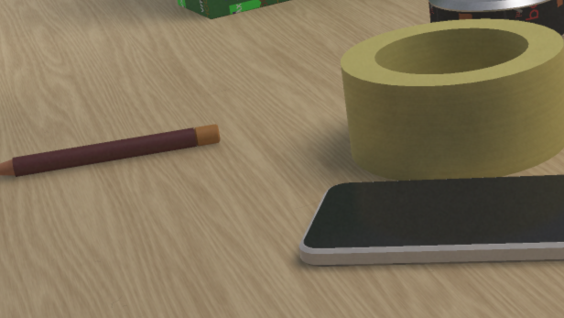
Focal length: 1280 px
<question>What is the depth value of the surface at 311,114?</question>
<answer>Its depth is about 711 millimeters.</answer>
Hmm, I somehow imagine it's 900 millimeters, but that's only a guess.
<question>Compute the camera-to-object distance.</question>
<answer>Around 711 millimeters.</answer>
